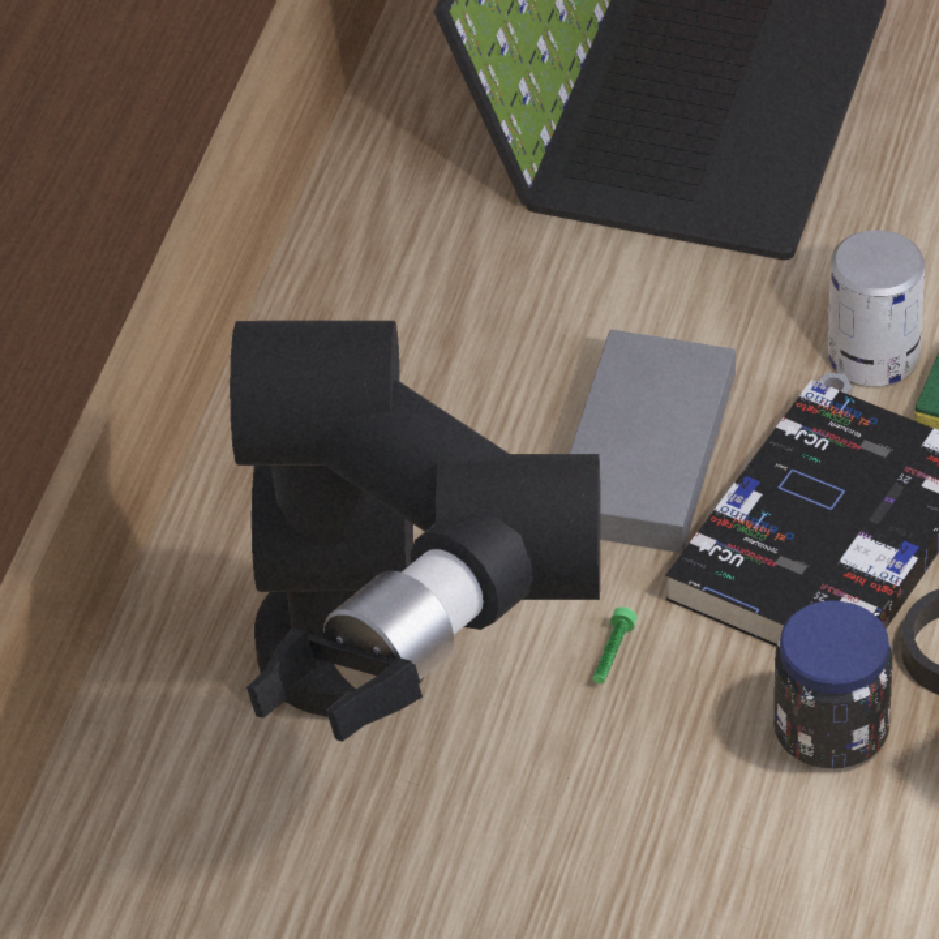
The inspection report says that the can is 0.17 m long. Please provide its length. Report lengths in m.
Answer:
0.17 m.
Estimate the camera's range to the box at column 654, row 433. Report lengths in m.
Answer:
About 4.54 m.
